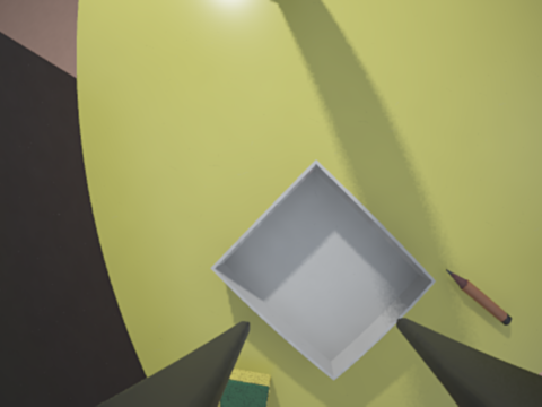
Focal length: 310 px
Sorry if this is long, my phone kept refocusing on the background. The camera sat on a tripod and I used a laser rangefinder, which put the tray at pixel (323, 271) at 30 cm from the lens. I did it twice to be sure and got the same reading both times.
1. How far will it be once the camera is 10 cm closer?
20 cm
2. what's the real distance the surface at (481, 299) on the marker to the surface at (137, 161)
~41.5 cm
